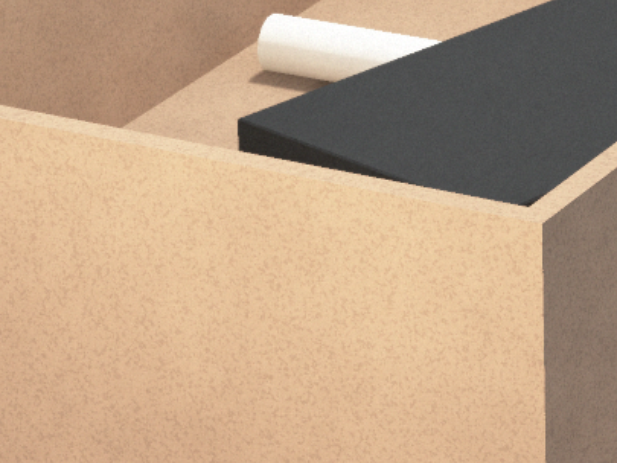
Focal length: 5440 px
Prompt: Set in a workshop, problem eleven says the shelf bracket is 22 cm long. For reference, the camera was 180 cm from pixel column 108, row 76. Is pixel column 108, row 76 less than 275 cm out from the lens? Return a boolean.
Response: True

